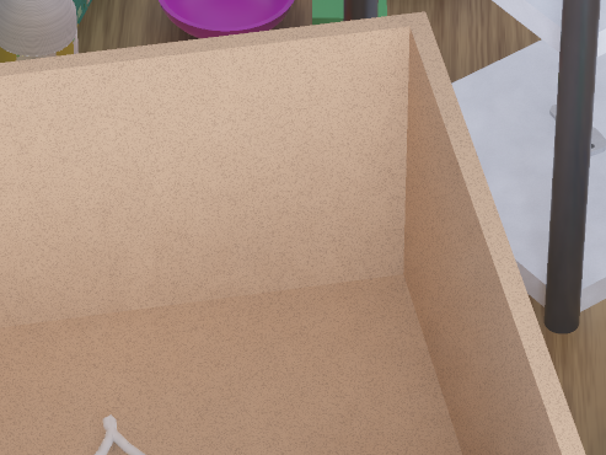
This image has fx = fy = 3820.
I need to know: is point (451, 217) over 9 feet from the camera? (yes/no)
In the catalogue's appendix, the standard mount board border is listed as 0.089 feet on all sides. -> no
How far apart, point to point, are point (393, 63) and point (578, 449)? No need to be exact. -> roughly 1 foot
